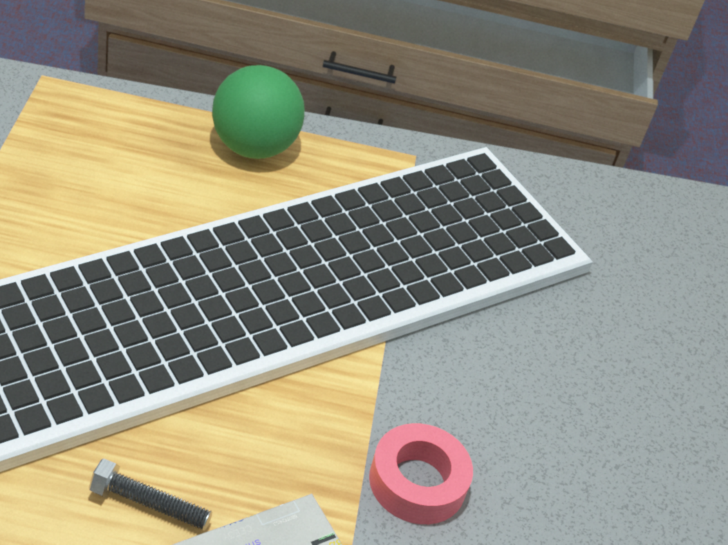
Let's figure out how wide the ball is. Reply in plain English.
I'd say 0.065 m.
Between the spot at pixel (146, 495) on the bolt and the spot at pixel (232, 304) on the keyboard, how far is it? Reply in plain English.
I'd say 0.149 m.
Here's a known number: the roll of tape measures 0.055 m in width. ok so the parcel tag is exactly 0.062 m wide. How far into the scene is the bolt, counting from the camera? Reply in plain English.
0.661 m from the camera.
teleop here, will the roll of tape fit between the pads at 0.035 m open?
No.
